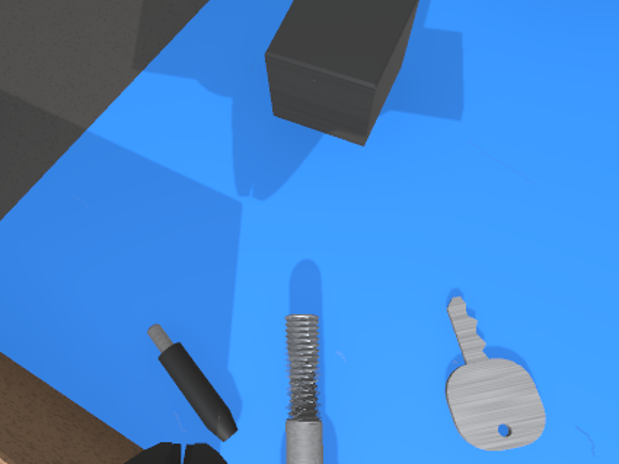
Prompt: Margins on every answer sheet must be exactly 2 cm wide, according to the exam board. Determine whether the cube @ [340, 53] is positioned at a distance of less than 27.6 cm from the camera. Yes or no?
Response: yes

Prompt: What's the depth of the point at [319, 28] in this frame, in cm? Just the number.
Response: 16.5

